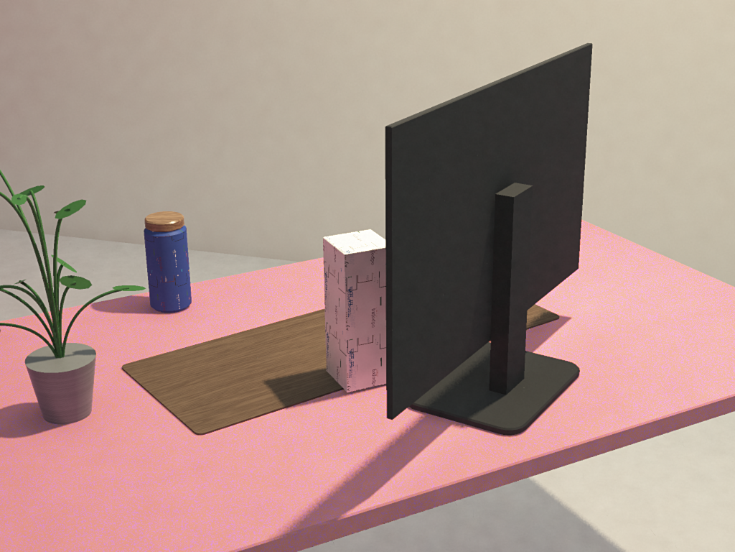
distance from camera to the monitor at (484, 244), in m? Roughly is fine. It's about 1.4 m away.
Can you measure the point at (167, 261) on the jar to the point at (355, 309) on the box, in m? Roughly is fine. They're about 0.4 m apart.
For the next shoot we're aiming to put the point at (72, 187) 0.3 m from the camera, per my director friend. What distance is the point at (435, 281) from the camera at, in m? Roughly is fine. 1.3 m or so.
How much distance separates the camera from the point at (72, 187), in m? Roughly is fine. 4.5 m.
